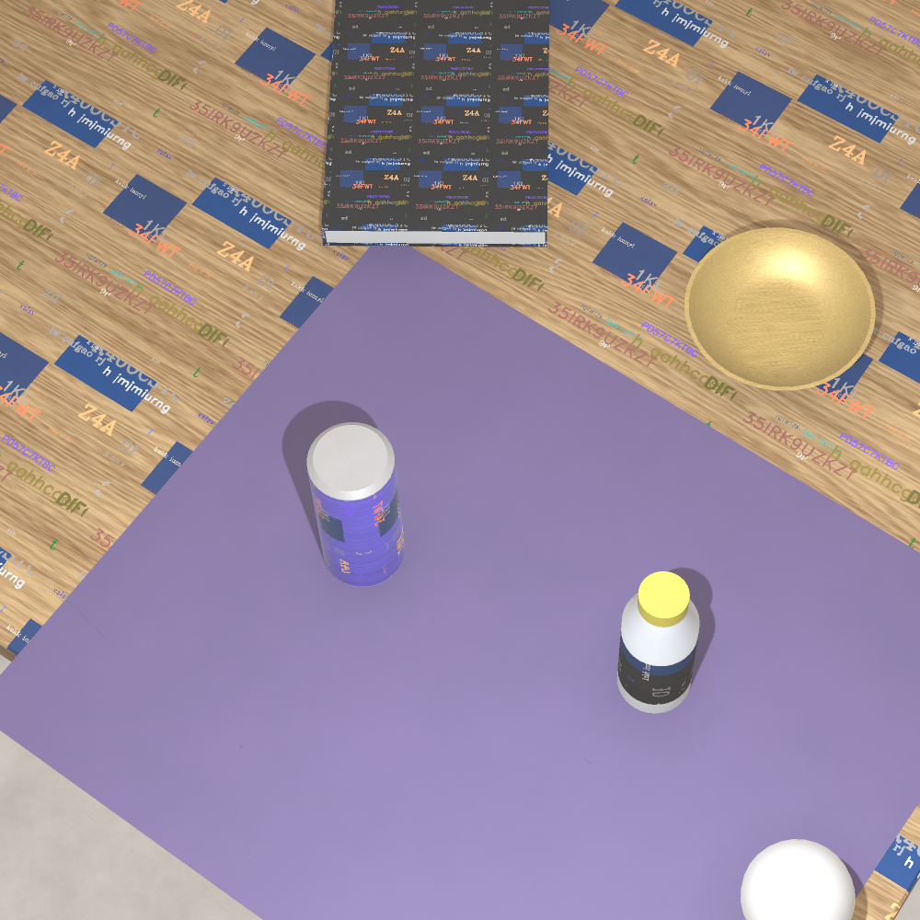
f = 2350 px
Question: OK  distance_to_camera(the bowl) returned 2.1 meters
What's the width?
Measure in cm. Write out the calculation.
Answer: Depth = 210.0 cm (from the question)
Edge pixels: (684, 309), (874, 309)
Size in the image = 874 - 684 = 190 px
True size = depth * size in the image / focal length = 210.0 * 190 / 2350 = 17.0 cm
